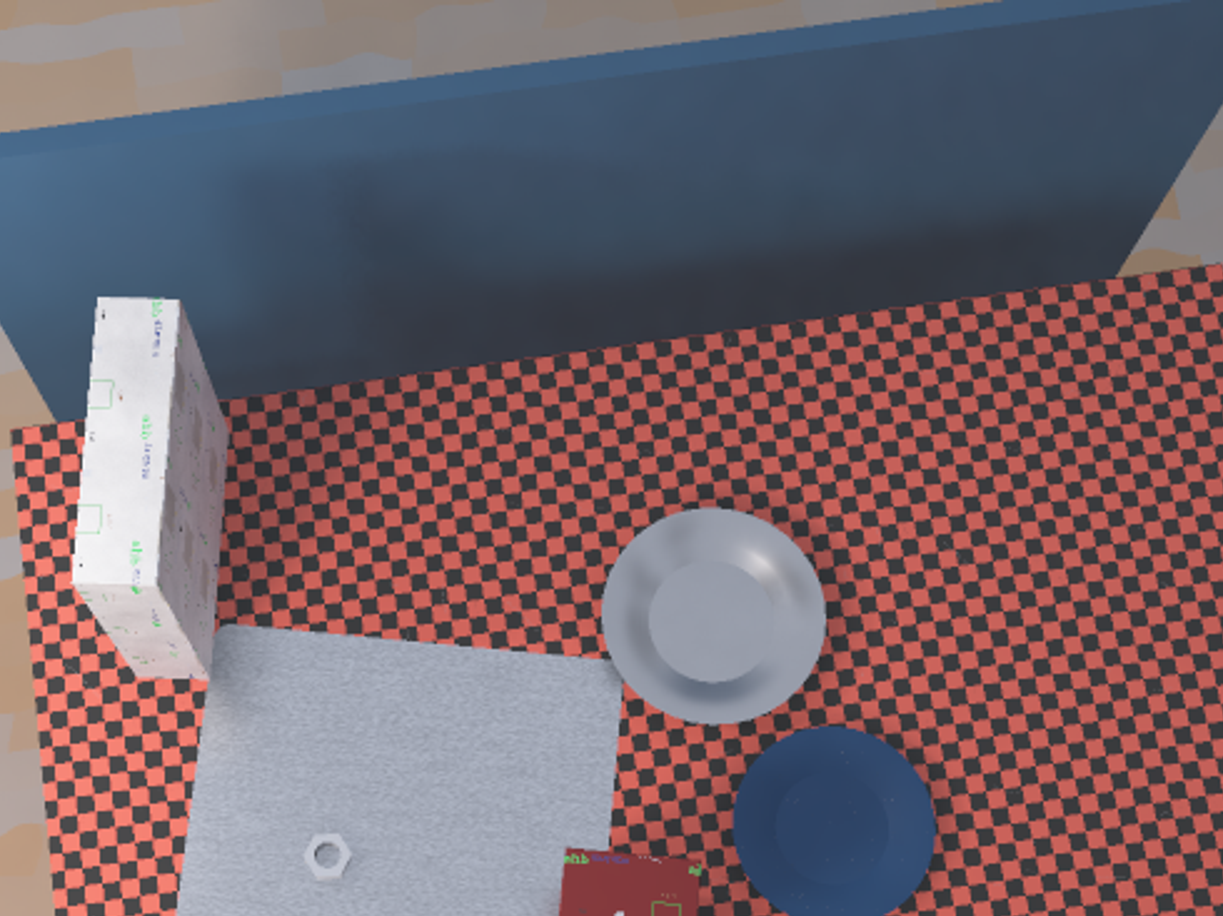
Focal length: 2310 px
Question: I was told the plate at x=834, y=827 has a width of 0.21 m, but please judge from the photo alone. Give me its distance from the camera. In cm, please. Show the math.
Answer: True span ≈ 15.3 cm
Edges: (762, 755), (905, 897)
Span in the image = √((905 - 762)² + (897 - 755)²) = 202 px
Depth = focal length · true span / span in the image = 2310 · 15.3 / 202 = 175.0 cm
